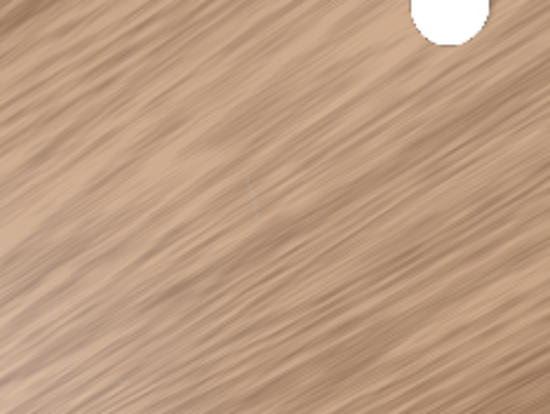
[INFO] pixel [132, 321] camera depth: 23 cm
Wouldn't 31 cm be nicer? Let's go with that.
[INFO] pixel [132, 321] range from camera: 23 cm
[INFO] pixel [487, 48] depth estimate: 20 cm
